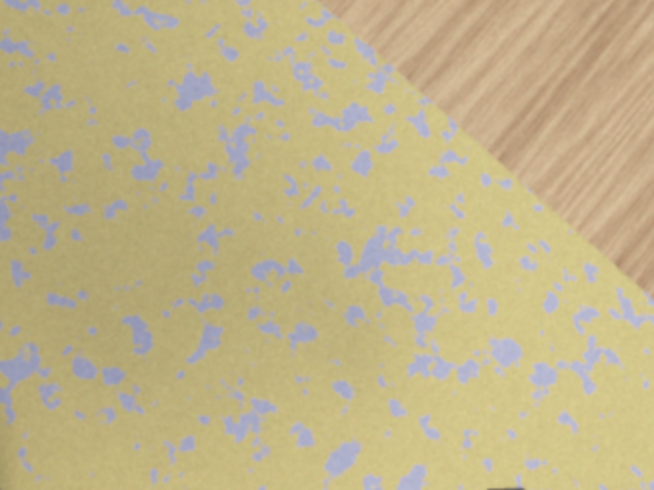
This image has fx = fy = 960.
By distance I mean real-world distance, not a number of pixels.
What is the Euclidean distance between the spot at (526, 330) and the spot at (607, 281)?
2.8 cm
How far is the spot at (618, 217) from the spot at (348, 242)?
79.9 cm
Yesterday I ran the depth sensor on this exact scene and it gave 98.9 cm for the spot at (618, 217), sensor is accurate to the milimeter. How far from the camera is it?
98.9 cm
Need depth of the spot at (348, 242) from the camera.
24.3 cm
